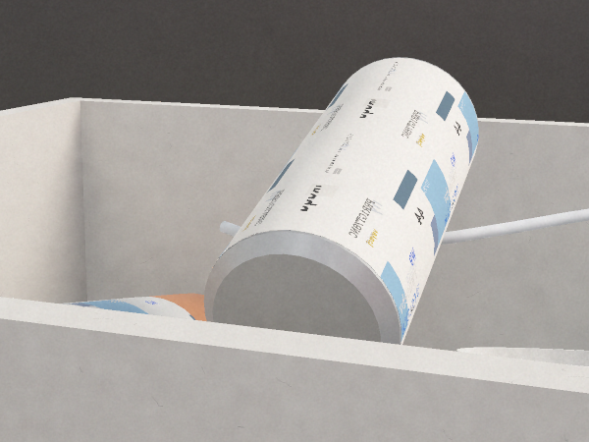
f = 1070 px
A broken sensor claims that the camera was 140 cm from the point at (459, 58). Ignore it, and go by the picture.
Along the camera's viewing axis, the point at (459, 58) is 103 cm out.
